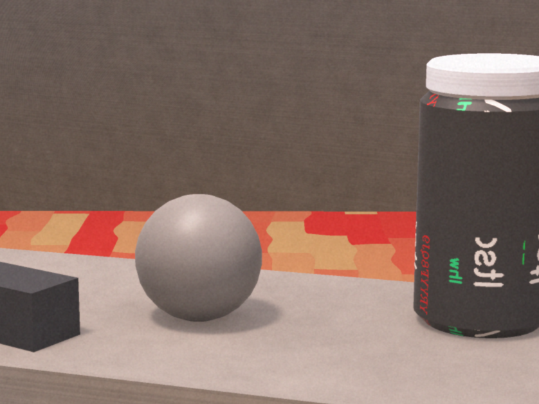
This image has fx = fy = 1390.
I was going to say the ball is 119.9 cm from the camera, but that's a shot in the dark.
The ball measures 6.5 cm across.
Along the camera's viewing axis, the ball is 69.5 cm out.
